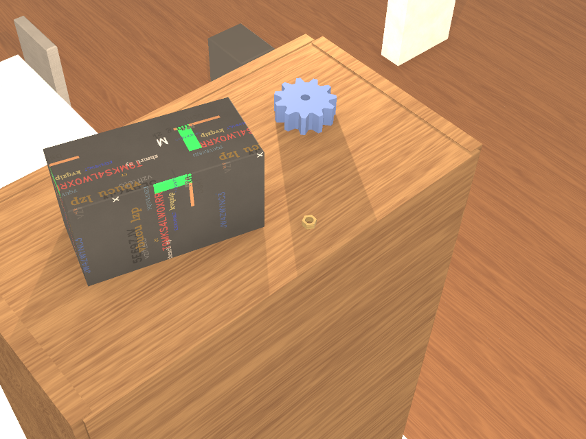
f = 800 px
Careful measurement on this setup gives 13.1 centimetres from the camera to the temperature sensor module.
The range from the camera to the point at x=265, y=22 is 333.3 centimetres.
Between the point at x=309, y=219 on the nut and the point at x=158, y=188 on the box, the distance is 13 centimetres.
